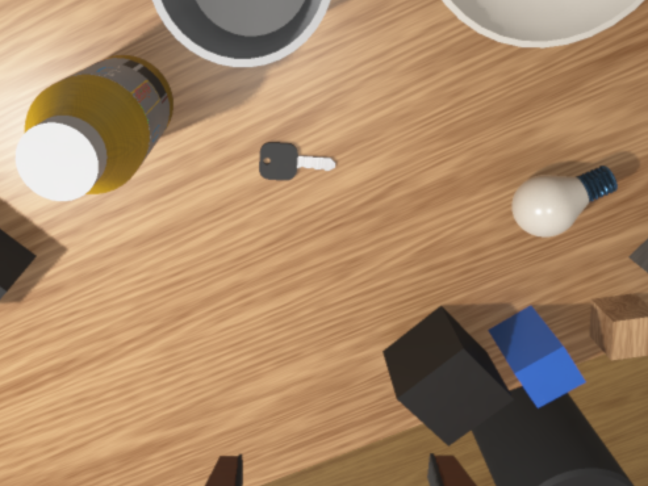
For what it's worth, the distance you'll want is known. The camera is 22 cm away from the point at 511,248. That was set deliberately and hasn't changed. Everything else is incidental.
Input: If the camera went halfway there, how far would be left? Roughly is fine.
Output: That would be 11 cm.
